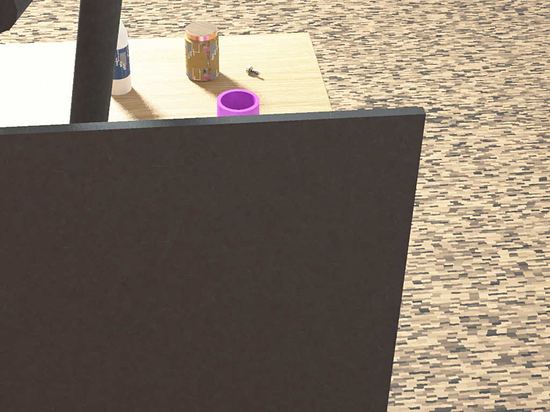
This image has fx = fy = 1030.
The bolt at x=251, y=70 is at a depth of 7.8 ft.
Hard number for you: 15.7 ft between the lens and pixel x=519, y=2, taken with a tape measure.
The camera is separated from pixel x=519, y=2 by 15.7 ft.
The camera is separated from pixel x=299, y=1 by 15.6 ft.
